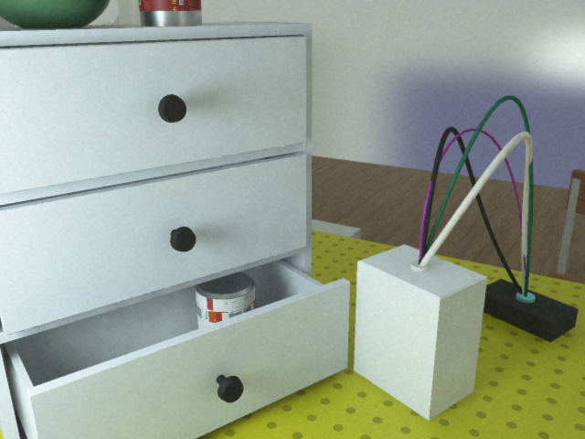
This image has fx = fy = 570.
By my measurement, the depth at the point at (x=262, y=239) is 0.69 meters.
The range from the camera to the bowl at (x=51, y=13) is 0.518 meters.
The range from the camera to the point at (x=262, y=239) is 0.69 meters.
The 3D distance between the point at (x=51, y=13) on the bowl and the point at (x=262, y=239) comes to 0.33 meters.
